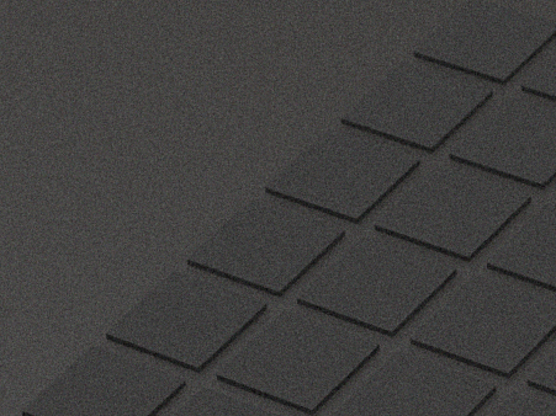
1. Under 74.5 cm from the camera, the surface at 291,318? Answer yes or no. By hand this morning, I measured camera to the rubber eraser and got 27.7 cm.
Yes.
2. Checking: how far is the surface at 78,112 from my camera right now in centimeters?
68.1 cm.
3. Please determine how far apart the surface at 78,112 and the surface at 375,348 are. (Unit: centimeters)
7.6 cm.
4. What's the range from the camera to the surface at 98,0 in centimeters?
70.5 cm.
